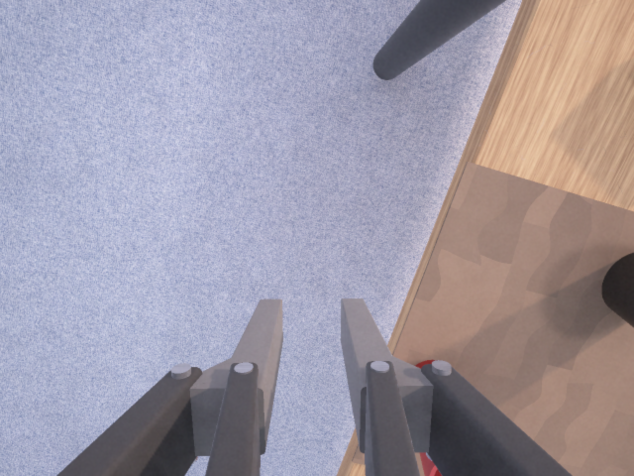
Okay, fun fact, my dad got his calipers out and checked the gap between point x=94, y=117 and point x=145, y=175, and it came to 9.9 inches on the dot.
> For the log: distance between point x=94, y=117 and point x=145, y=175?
Based on your figure, 9.9 inches.
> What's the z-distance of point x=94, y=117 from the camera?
50 inches from the camera.
